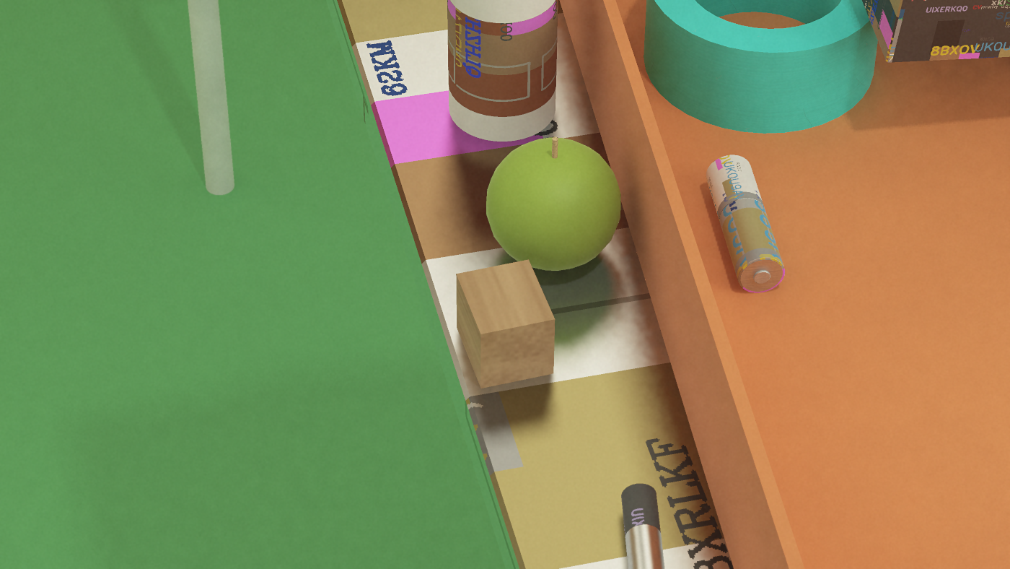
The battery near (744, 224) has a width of 2.1 centimetres.
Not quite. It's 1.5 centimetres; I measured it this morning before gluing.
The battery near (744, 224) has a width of 1.5 centimetres.
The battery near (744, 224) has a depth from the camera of 83.6 centimetres.
